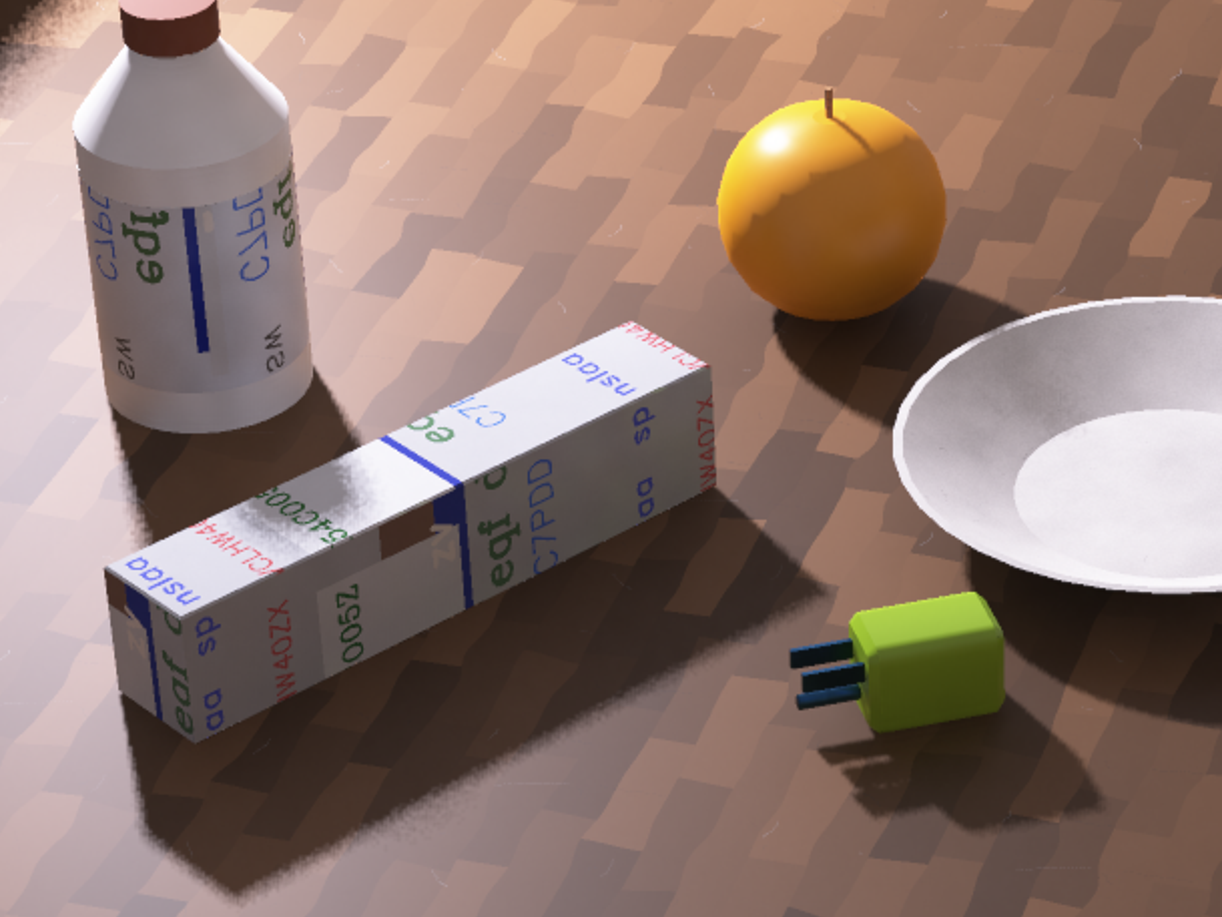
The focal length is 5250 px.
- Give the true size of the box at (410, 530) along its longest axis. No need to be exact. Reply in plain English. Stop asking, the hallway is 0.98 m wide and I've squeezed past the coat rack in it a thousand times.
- It's 0.2 m long.
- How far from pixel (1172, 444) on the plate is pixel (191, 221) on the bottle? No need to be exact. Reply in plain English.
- It's about 0.3 m.
